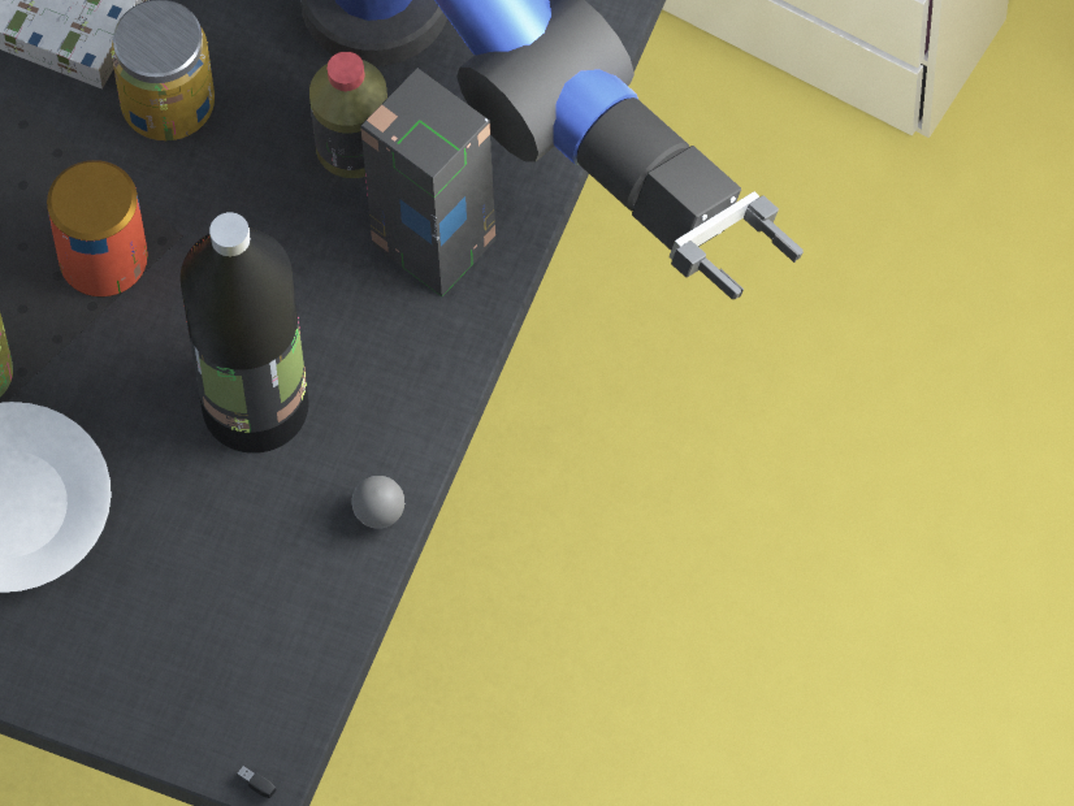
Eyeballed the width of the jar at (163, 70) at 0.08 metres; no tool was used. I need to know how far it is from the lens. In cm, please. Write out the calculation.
Physical span ~ 7.8 cm
Edge pixels: (116, 77), (210, 62)
Span in pixels = sqrt((210 - 116)**2 + (77 - 62)**2) = 95 px
Focal length ~ 5530 px
Depth = focal length * physical span / span in pixels = 5530 * 7.8 / 95 = 454.0 cm
